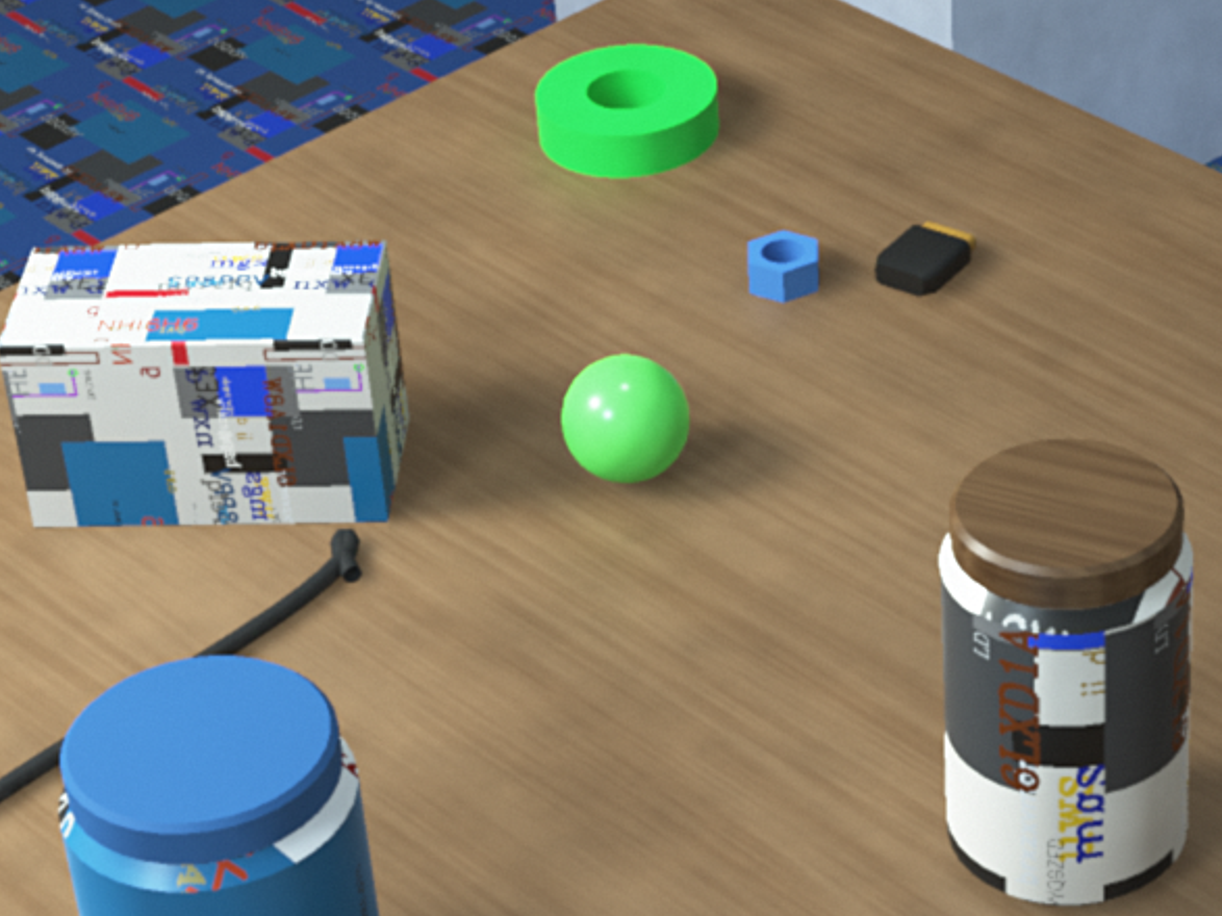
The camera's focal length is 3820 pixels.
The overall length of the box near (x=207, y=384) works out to 137 mm.
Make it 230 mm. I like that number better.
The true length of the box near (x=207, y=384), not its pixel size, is 137 mm.
